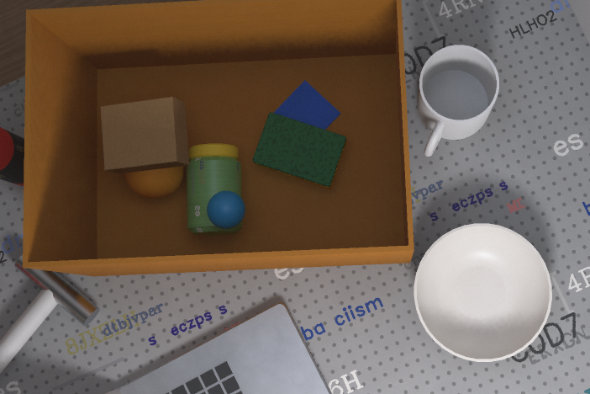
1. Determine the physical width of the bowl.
155mm
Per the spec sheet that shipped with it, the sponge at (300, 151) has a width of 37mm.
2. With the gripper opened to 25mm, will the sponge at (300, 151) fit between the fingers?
no
